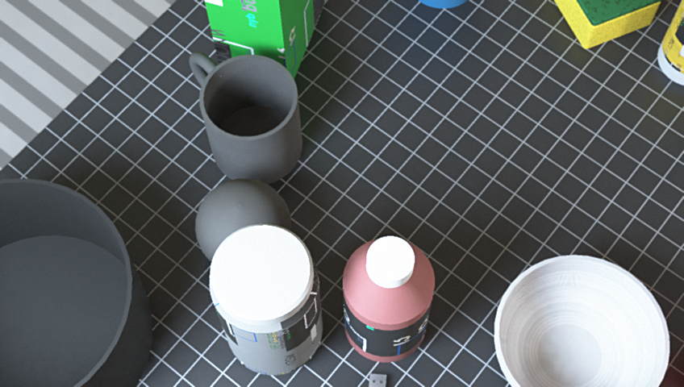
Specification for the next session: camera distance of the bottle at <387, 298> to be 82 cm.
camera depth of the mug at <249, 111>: 87 cm
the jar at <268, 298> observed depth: 67 cm
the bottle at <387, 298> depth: 69 cm
